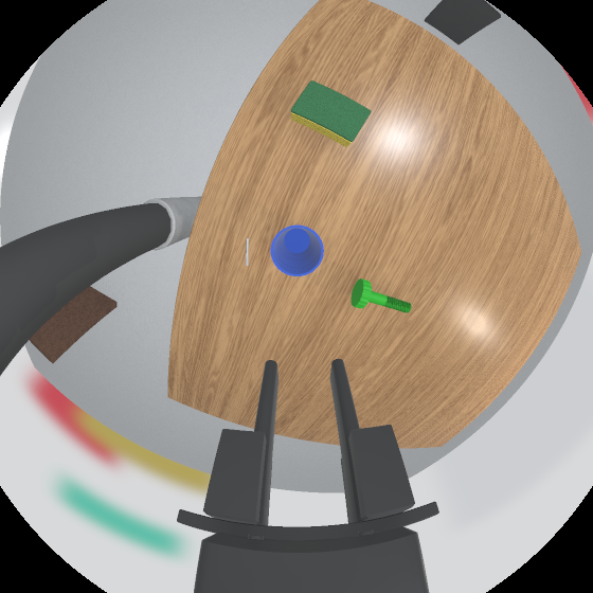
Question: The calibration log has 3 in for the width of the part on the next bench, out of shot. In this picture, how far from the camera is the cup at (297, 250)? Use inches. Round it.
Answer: 13

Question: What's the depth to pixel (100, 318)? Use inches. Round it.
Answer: 47

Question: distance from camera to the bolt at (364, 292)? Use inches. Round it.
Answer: 13

